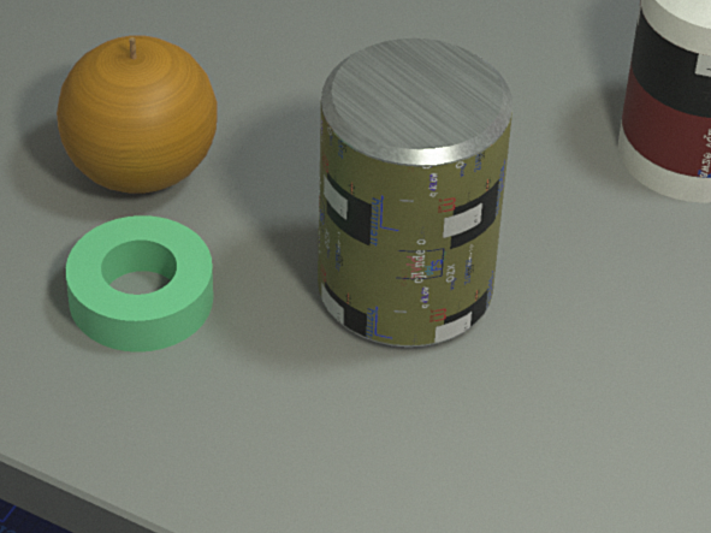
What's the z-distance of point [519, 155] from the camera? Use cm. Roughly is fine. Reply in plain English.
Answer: Roughly 91 centimeters from the viewpoint.
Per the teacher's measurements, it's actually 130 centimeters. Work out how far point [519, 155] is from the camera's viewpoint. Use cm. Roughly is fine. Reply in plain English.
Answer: 130 centimeters.
